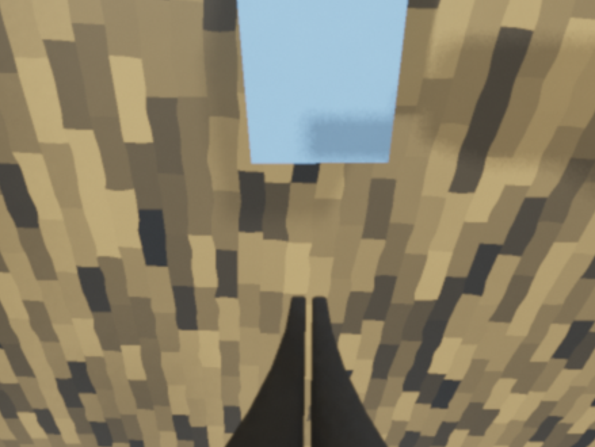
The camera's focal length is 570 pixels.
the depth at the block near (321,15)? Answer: 0.174 m or so.
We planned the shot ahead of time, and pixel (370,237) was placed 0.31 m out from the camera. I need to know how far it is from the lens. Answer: The camera is 0.31 m from pixel (370,237).
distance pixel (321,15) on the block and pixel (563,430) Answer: Straight line: 0.428 m.
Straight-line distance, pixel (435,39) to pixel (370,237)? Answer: It comes to 0.118 m.
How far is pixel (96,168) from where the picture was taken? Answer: 0.276 m.
